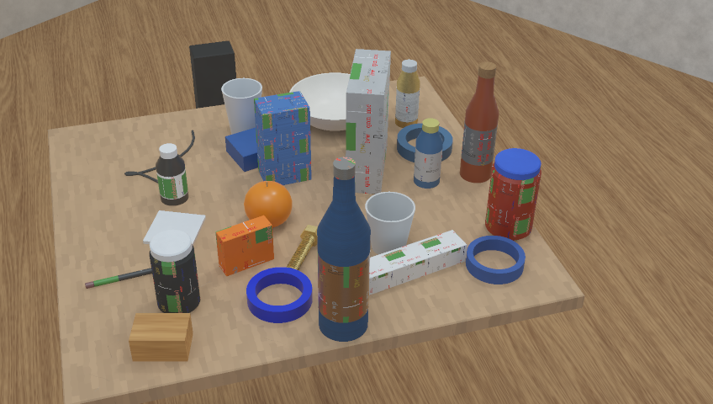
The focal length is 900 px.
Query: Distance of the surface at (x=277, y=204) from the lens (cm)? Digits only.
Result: 153
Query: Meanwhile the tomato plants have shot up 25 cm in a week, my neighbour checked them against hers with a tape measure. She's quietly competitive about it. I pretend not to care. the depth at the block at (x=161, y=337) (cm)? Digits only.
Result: 130
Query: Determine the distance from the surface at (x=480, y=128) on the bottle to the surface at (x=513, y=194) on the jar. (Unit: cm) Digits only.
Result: 18
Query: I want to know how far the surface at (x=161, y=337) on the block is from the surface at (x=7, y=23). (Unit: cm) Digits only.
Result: 320
